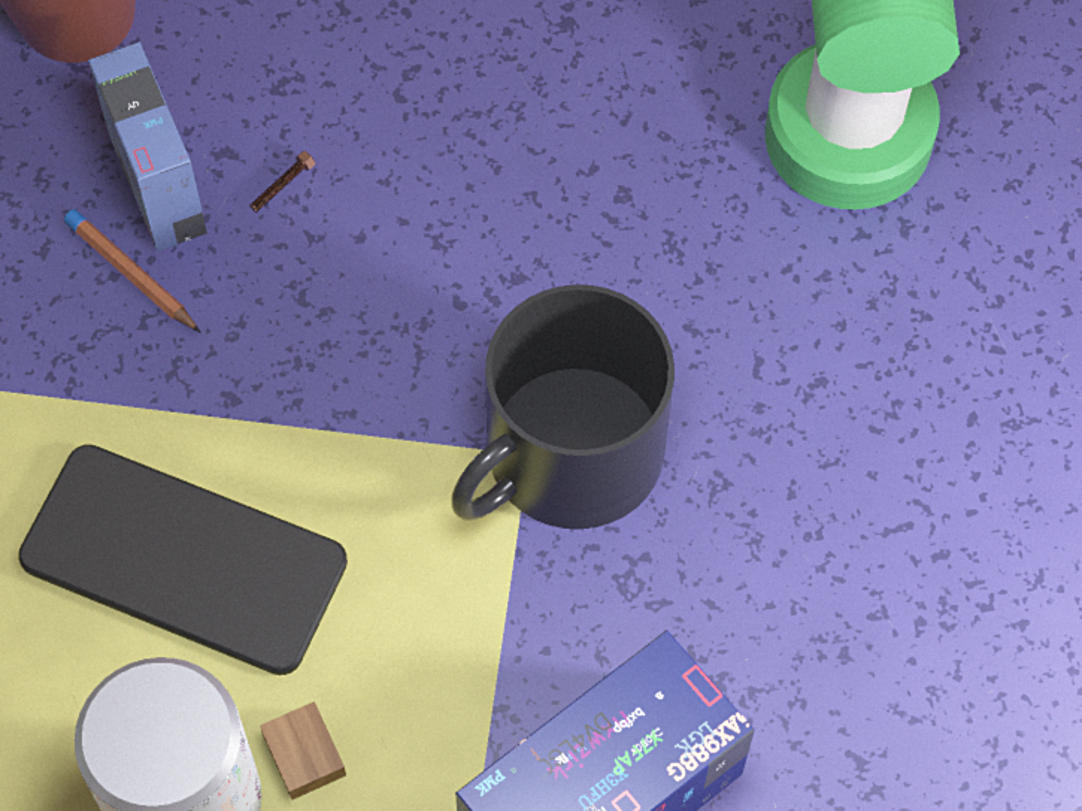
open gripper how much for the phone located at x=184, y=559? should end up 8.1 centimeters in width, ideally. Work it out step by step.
Distance from the camera ≈ 127.8 cm
Edge pixels: (155, 624), (209, 491)
Apparent span = √((209 - 155)² + (624 - 491)²) = 144 px
Focal length ≈ 2560 px
Real span = distance from the camera · apparent span / focal length = 127.8 · 144 / 2560 = 7.2 cm
